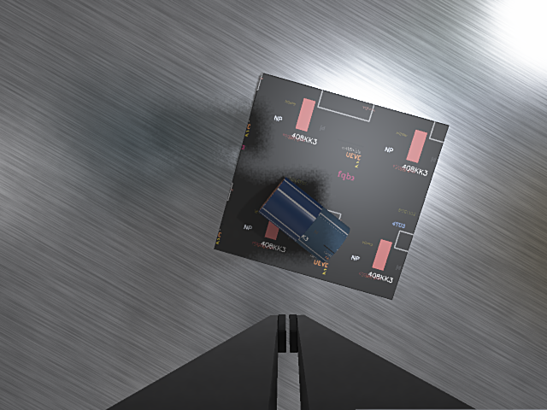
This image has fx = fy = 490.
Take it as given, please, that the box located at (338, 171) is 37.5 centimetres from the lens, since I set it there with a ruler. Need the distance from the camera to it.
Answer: 37.5 centimetres.
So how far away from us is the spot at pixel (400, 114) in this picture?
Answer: About 36.8 centimetres.
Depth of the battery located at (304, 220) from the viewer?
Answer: About 34.8 centimetres.
